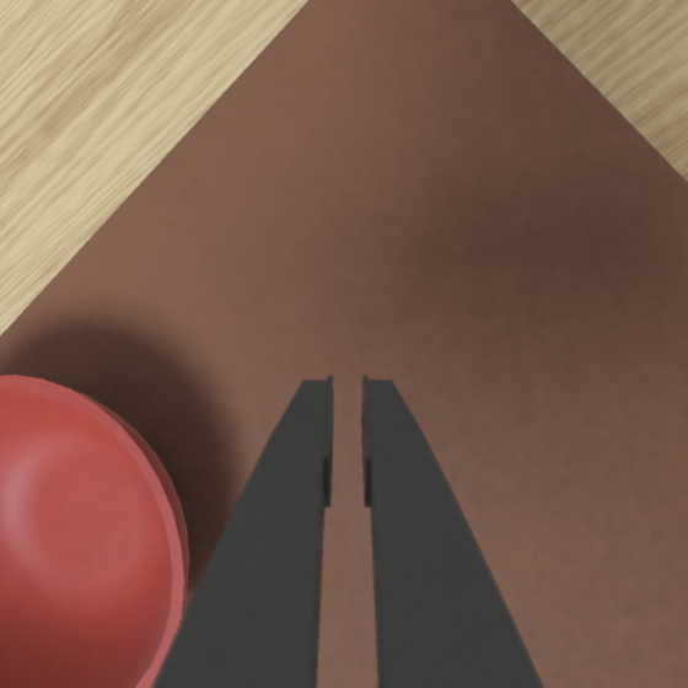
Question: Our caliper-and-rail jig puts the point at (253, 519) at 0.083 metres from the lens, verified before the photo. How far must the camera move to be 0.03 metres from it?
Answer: Going by the figure you gave, it's 0.053 metres.

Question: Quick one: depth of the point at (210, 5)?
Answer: 0.2 metres.

